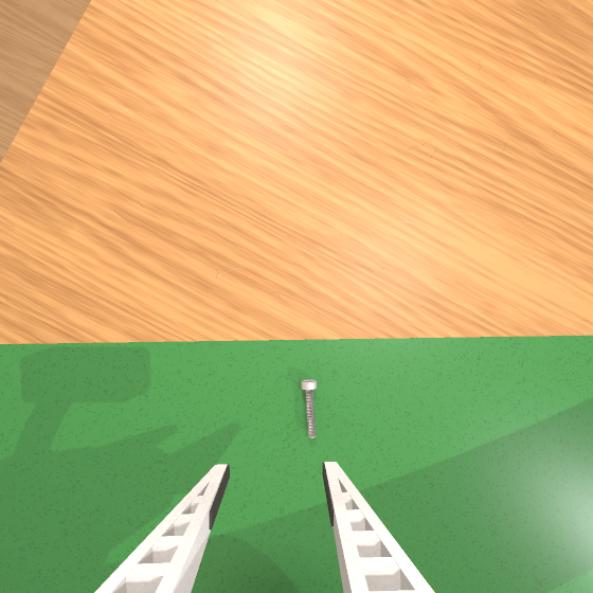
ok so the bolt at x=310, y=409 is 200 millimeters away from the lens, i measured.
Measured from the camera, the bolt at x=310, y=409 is 200 millimeters away.
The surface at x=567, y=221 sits 214 millimeters from the camera.
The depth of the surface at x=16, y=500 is 200 millimeters.
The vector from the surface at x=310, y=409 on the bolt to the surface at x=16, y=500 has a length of 186 millimeters.
